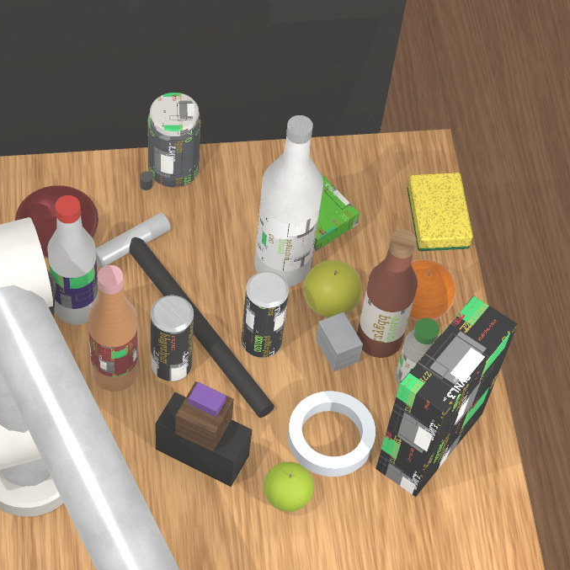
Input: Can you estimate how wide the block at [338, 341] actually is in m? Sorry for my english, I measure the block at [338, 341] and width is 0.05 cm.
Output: It looks closer to 0.05 m, so I'd double-check that 0.05 cm.
